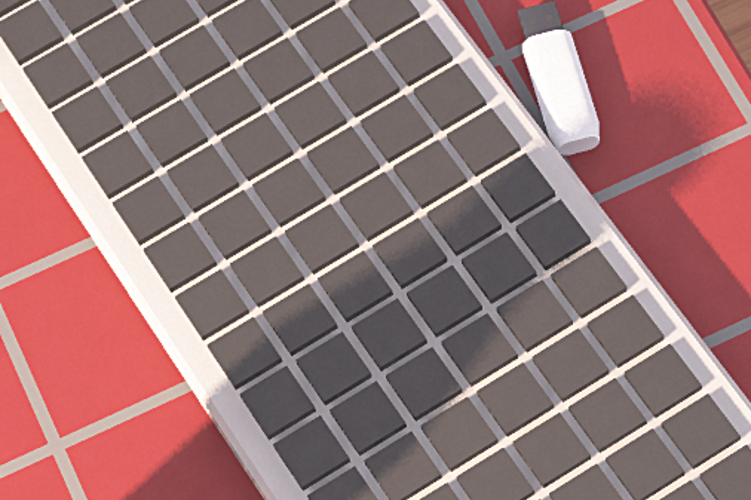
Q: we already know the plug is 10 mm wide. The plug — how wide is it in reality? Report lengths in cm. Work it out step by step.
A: Actual span = 1.0 cm (your figure)
So the width is 1.0 cm.
